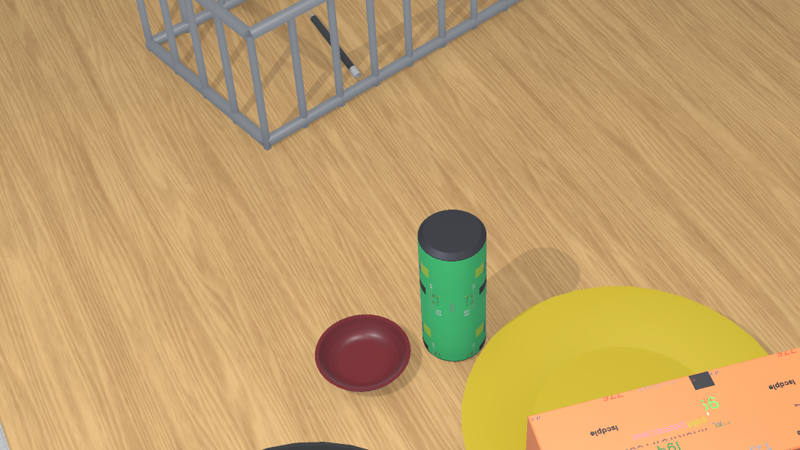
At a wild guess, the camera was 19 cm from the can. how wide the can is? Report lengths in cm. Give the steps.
Distance ~ 99.7 cm
Edges: (419, 285), (486, 285)
Apparent size = 486 - 419 = 67 px
Focal length ~ 1280 px
Physical size = distance * apparent size / focal length = 99.7 * 67 / 1280 = 5.2 cm
